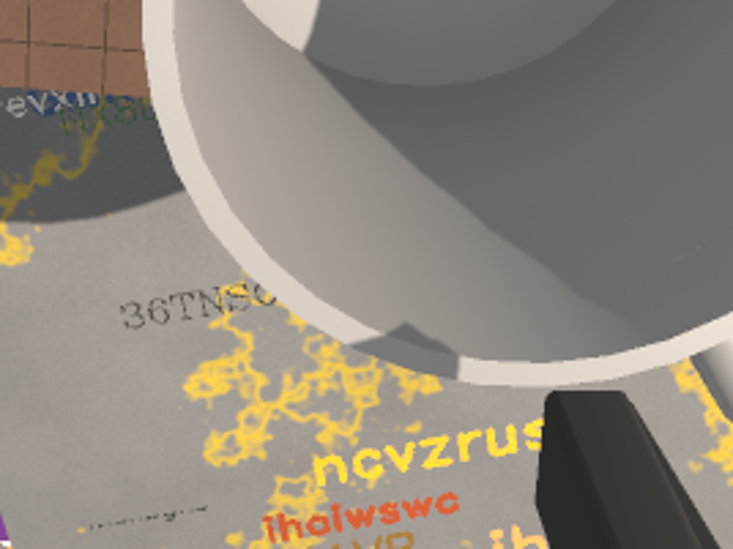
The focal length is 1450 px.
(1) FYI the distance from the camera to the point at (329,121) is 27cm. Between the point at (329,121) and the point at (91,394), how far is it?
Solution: about 10.6cm
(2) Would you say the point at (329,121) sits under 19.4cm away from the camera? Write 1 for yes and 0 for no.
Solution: 0
